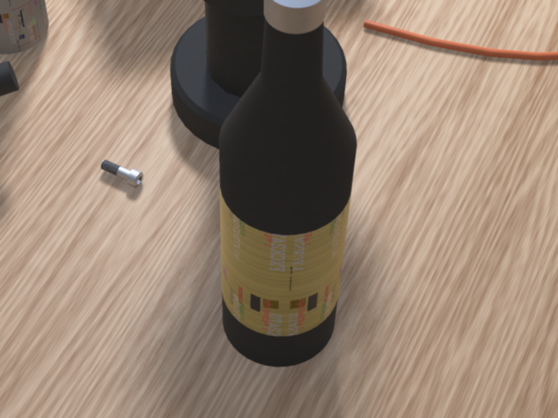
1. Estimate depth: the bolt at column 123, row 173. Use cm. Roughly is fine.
86 cm
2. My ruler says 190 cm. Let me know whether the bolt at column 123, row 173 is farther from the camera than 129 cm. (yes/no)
Yes
